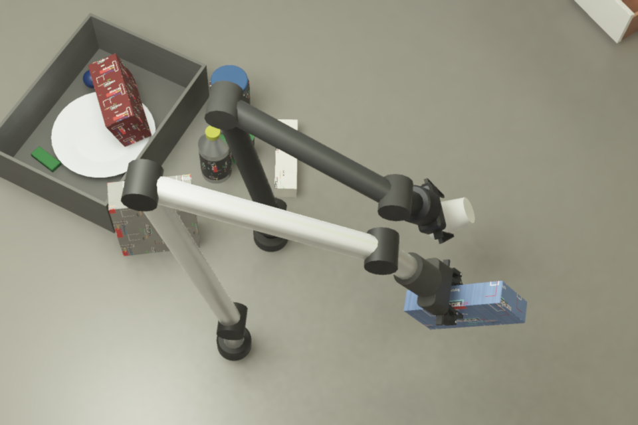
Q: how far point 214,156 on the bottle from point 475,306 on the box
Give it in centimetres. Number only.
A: 68
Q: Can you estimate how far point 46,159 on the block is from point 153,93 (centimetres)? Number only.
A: 29
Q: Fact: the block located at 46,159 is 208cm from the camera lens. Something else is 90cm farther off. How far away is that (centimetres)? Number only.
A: 298
